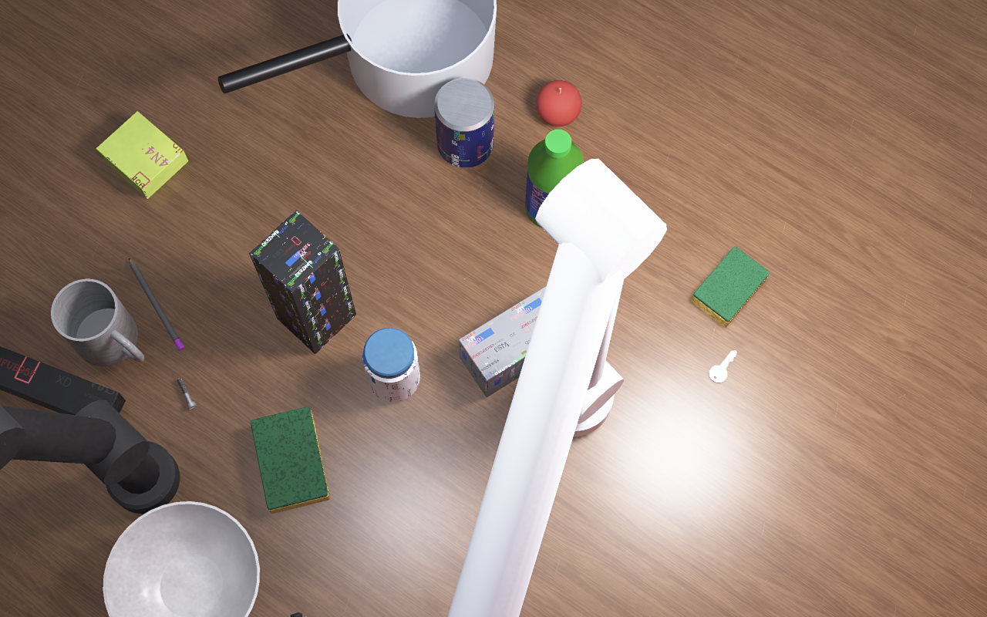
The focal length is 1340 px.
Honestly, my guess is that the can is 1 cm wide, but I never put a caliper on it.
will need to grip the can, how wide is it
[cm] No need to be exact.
7
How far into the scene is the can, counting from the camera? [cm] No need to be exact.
163
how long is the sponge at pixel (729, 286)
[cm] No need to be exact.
9
